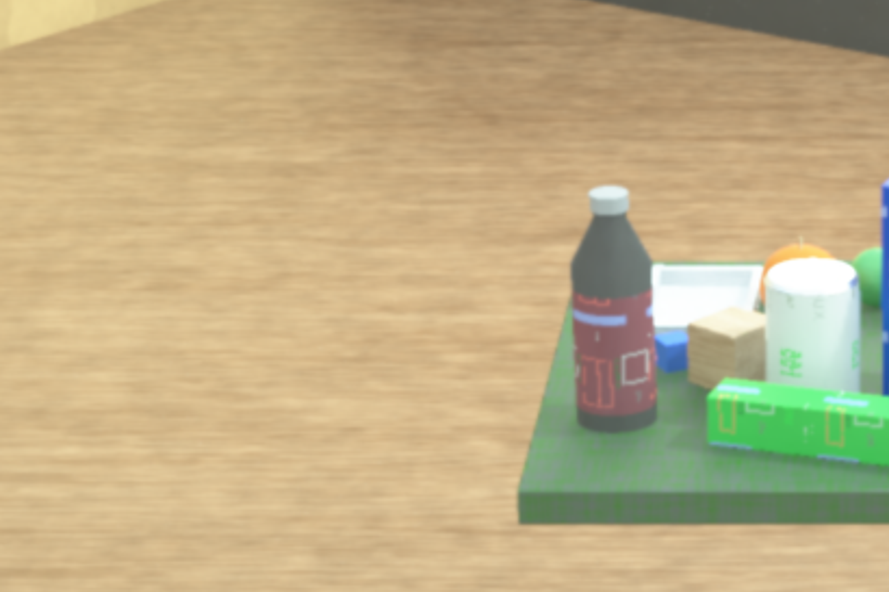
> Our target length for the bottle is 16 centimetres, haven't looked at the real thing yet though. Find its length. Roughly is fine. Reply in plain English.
The longest visible dimension of the bottle is 19 centimetres.
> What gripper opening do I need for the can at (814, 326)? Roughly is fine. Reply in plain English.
The physical width of the can at (814, 326) comes out to 7 centimetres.
